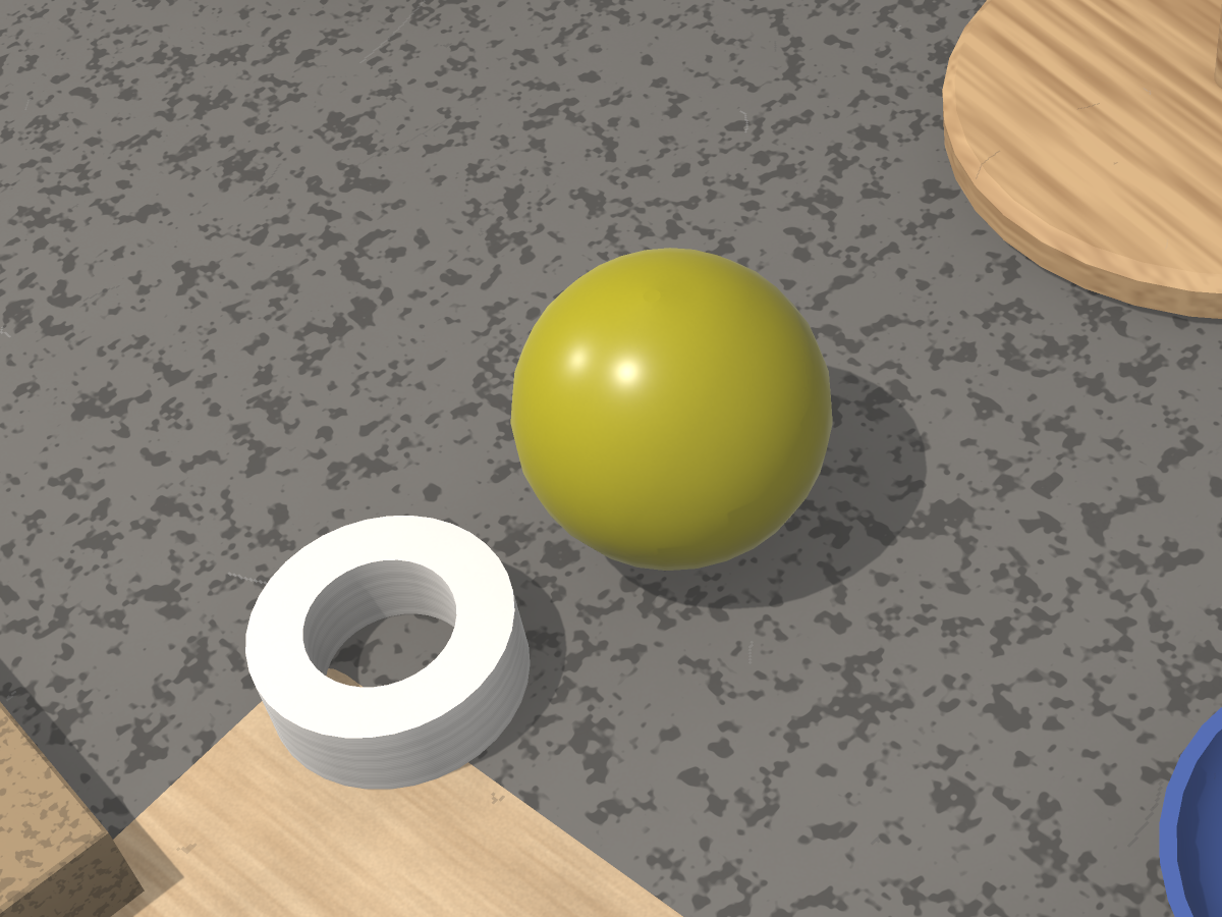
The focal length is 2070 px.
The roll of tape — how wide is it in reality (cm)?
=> 5.4
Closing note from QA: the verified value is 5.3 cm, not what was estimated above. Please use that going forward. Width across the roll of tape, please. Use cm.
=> 5.3
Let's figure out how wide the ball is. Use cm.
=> 6.3
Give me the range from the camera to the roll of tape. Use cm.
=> 39.8
